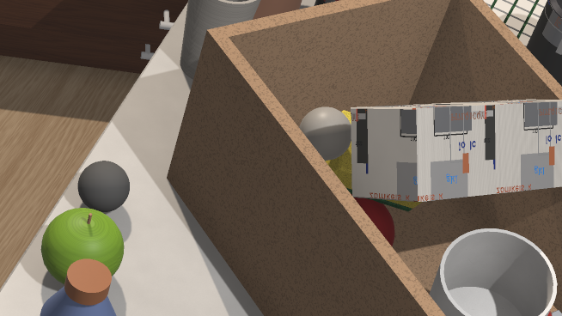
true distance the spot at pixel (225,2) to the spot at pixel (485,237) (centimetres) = 33.1
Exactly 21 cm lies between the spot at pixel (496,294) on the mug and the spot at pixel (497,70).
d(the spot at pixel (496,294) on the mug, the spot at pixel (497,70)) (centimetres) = 21
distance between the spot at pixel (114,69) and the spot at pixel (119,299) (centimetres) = 130
